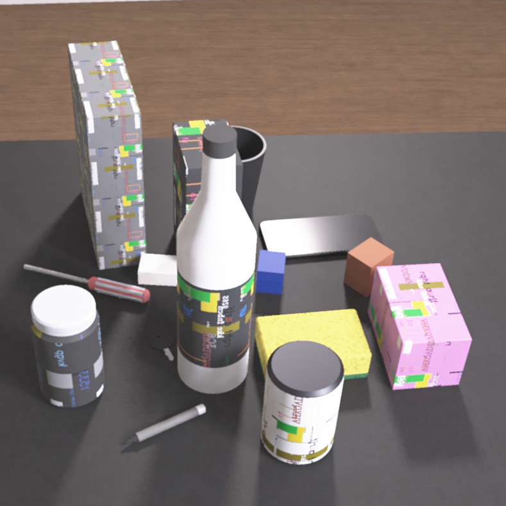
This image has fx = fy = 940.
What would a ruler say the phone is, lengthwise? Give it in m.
0.15 m

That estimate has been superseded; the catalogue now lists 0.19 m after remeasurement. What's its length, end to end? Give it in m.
0.19 m

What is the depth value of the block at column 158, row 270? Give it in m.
1.4 m

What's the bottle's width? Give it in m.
0.093 m

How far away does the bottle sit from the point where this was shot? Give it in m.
1.123 m

